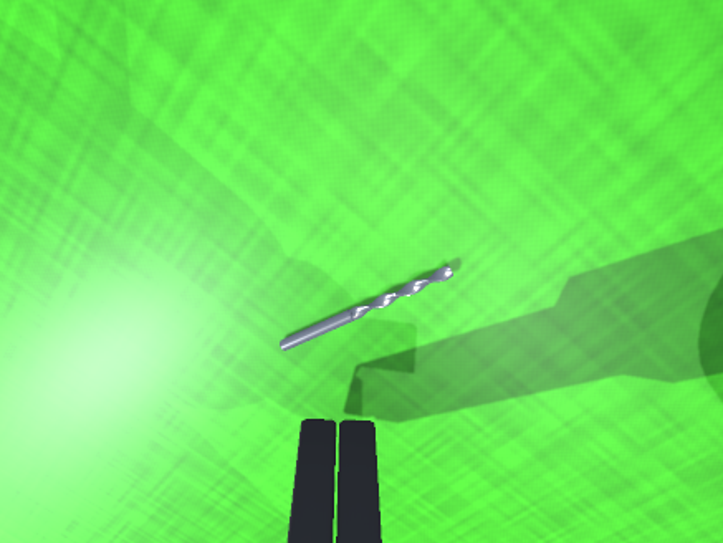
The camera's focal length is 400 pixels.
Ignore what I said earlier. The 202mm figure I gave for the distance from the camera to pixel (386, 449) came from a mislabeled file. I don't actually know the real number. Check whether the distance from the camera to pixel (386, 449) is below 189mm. Yes
